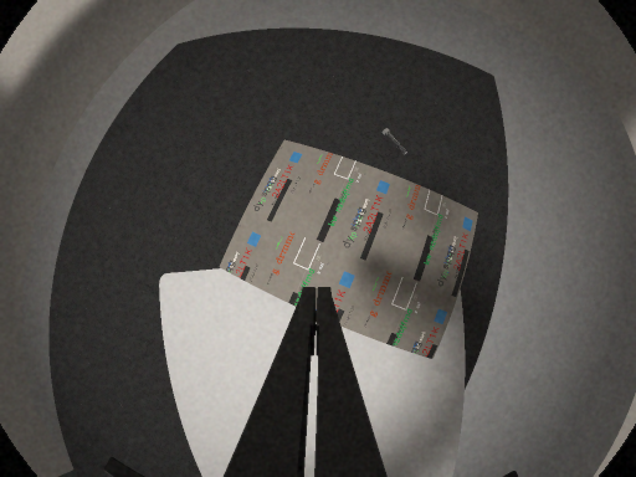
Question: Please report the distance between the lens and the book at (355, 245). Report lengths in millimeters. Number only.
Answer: 222

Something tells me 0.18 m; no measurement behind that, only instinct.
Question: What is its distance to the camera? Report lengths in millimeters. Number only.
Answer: 222

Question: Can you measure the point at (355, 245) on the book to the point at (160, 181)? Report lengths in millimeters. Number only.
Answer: 303

